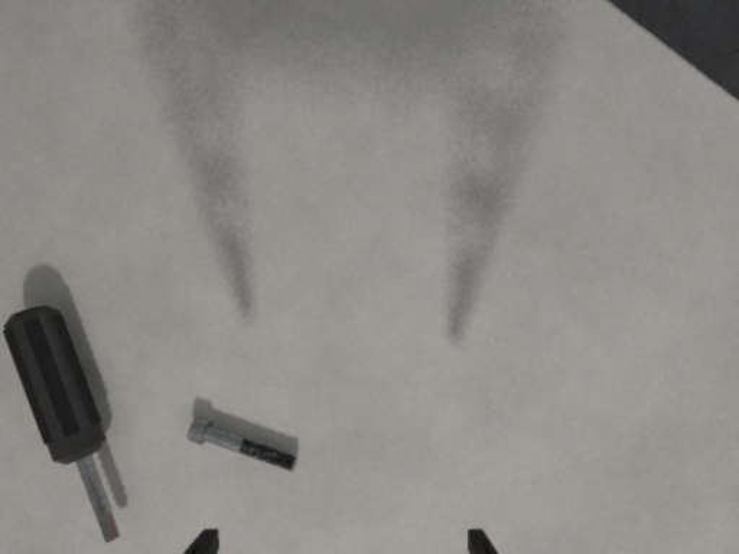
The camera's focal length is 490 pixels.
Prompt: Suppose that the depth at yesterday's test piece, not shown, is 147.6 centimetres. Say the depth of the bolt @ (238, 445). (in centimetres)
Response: 18.1 centimetres.

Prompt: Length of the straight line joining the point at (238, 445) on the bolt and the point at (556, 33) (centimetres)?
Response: 18.7 centimetres.

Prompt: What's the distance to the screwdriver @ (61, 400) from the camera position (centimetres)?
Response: 17.8 centimetres.

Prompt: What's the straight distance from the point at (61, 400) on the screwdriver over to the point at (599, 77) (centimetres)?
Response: 22.4 centimetres.

